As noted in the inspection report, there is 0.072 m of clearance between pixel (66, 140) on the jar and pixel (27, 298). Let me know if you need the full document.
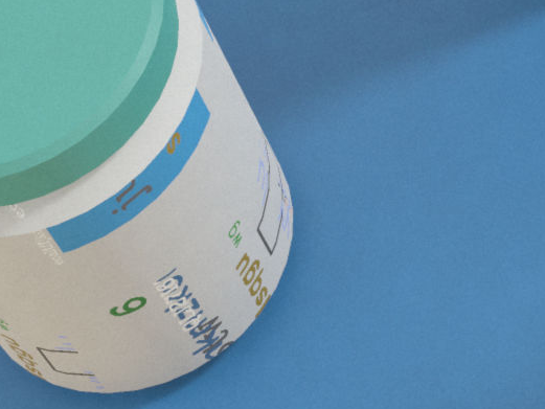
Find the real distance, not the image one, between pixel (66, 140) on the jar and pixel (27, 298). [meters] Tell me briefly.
From what you told me, 0.072 m.
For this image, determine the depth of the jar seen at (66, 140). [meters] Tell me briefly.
0.625 m from the camera.
